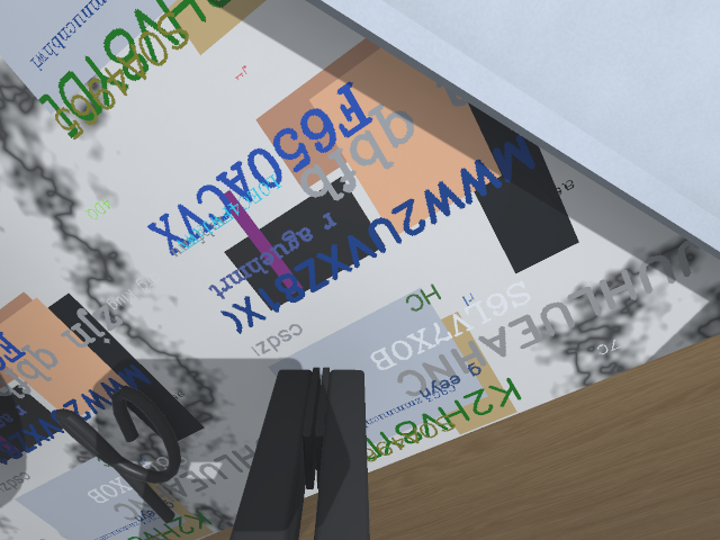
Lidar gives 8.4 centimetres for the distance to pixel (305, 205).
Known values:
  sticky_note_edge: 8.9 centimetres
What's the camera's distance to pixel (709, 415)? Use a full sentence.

The z-distance from the camera to pixel (709, 415) is 85.2 centimetres.

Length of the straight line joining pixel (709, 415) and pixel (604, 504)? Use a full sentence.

The straight-line distance between pixel (709, 415) and pixel (604, 504) is 36.2 centimetres.

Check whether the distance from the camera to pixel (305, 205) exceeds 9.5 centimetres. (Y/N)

N

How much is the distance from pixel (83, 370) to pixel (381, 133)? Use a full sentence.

The vector from pixel (83, 370) to pixel (381, 133) has a length of 10.9 centimetres.

